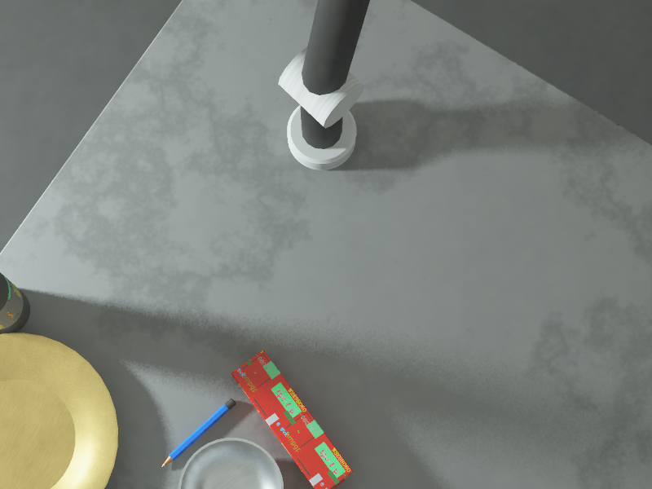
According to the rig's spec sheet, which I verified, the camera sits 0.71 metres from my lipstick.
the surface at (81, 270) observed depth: 1.66 metres
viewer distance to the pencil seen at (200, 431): 1.6 metres
